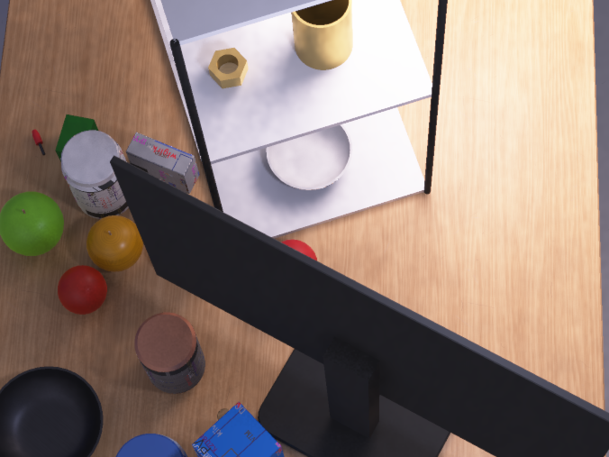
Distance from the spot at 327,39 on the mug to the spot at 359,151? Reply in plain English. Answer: A straight line from the spot at 327,39 on the mug to the spot at 359,151 would be 36 cm long.
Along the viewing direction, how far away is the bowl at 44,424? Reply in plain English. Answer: The bowl at 44,424 has a depth from the camera of 187 cm.
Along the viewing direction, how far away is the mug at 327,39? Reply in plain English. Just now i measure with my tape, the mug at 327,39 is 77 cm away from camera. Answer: Along the camera's viewing axis, the mug at 327,39 is 77 cm out.
